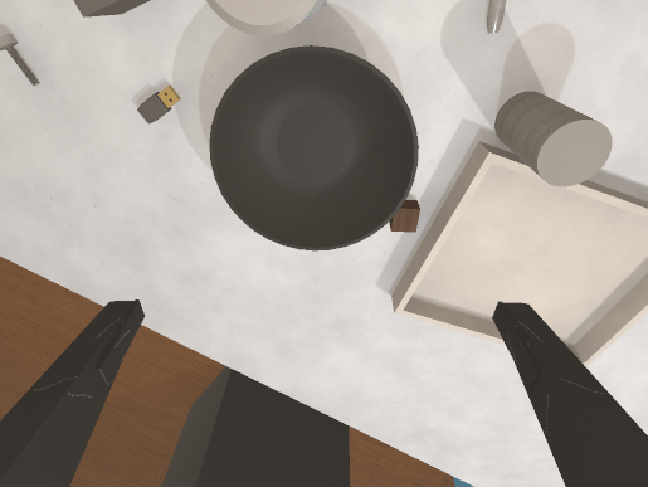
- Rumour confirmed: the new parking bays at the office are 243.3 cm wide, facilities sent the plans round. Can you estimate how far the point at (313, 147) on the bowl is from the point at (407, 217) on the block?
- Somewhere around 9.7 cm.
